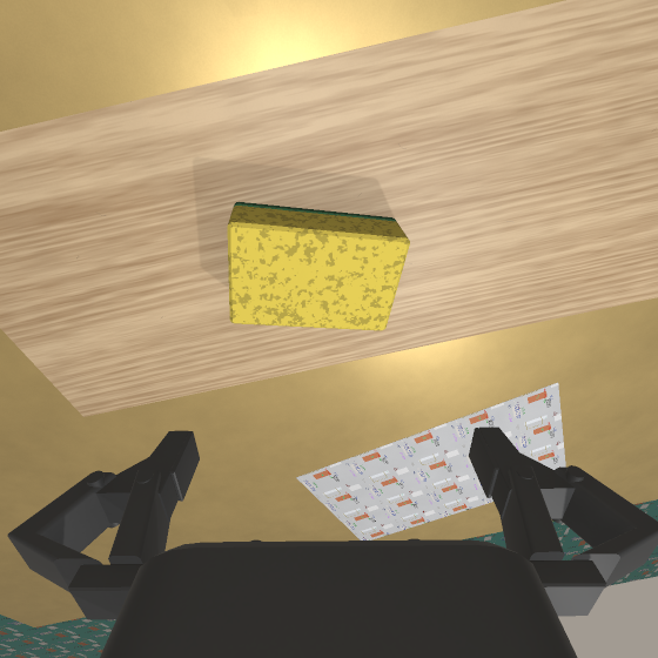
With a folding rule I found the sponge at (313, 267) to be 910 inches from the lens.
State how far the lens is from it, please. Roughly 8.6 inches. The 910 inches figure must have the wrong number or unit.
